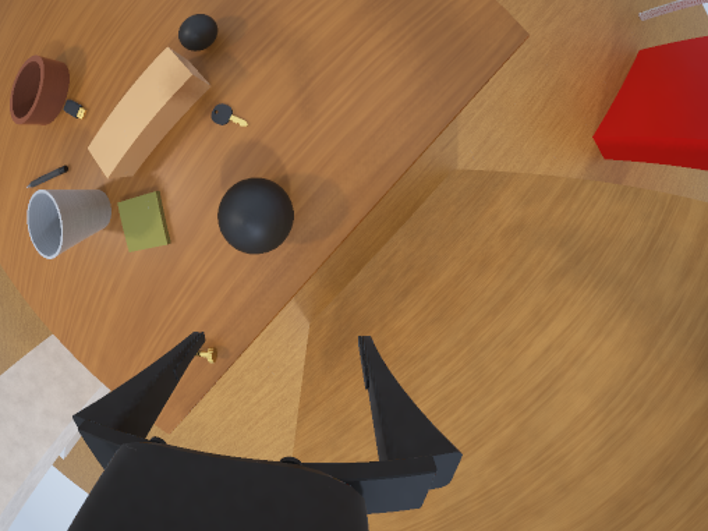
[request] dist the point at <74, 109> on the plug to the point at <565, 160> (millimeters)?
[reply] 1496 millimeters
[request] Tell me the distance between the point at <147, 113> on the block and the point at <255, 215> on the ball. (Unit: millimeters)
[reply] 147 millimeters
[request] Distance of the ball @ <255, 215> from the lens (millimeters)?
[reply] 212 millimeters
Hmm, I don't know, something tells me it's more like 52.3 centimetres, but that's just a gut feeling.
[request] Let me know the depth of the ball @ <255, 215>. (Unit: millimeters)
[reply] 212 millimeters
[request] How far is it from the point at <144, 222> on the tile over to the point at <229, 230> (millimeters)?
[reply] 135 millimeters
